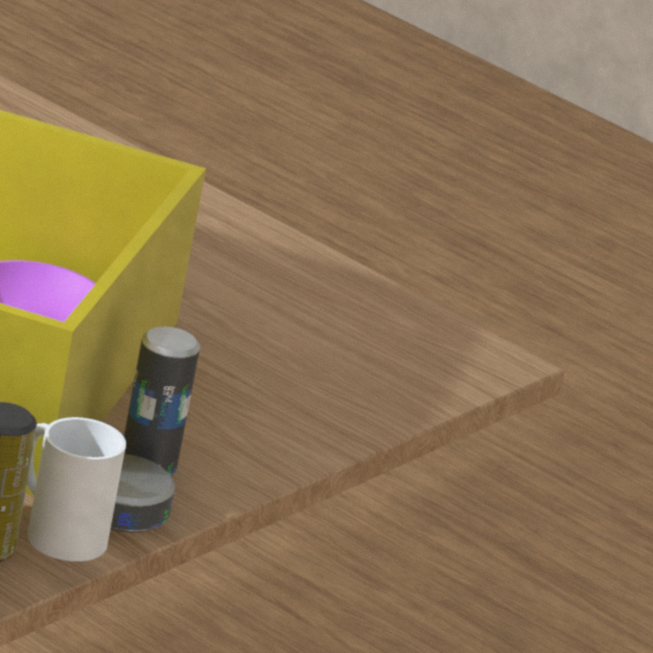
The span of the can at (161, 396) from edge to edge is 0.05 metres.
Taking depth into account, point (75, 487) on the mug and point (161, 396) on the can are 0.17 metres apart.
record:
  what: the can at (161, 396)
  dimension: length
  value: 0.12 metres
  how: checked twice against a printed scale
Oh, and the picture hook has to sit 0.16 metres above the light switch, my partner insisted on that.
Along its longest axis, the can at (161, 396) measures 0.12 metres.
